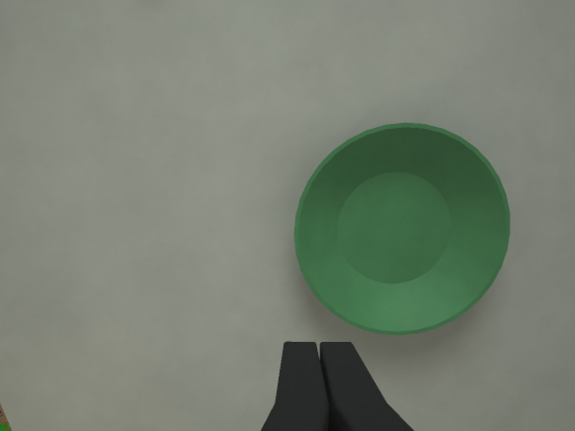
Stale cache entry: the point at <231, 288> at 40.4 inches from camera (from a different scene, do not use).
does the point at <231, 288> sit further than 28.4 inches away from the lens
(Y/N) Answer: N
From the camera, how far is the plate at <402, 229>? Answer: Along the camera's viewing axis, the plate at <402, 229> is 12 inches out.
